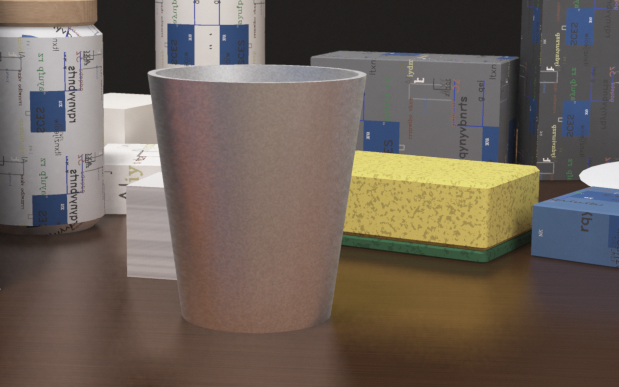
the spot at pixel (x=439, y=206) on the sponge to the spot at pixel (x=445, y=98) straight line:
25 cm
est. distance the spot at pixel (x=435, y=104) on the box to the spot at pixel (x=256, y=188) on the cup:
40.9 cm
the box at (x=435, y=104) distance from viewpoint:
91.9 cm
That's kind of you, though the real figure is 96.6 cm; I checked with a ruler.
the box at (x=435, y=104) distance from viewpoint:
96.6 cm
